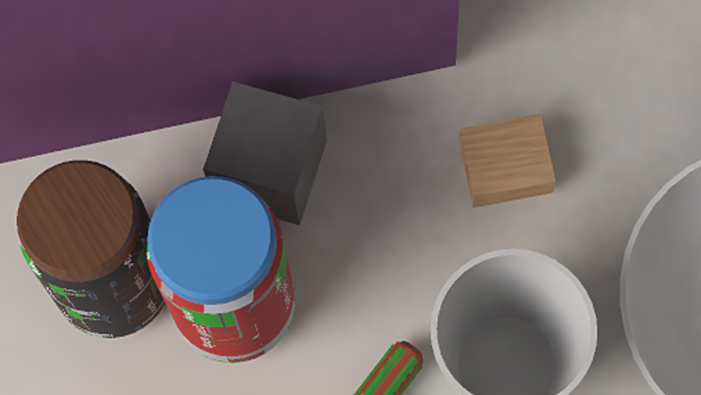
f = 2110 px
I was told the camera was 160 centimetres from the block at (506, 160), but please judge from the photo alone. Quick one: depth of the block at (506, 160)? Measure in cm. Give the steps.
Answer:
True span ≈ 4.5 cm
Edges: (464, 168), (548, 152)
Span in pixels = sqrt((548 - 464)^2 + (168 - 152)^2) = 86 px
Distance = focal length * true span / span in pixels = 2110 * 4.5 / 86 = 110.4 cm
